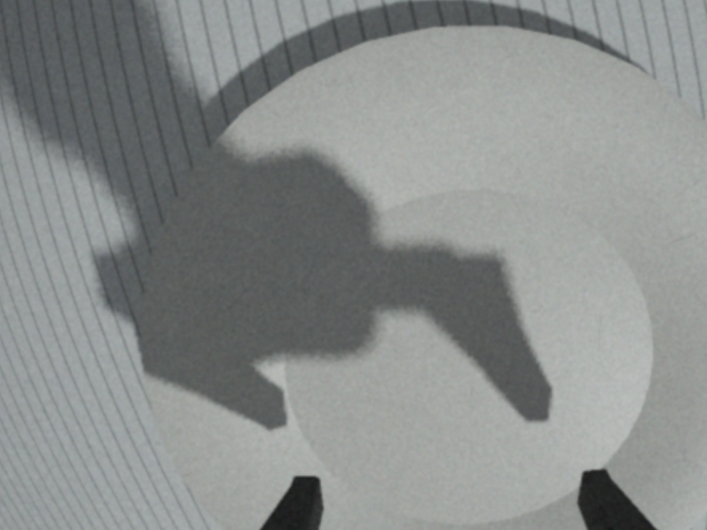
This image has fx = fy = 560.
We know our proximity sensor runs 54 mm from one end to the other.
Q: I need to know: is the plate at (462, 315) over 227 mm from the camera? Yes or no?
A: No
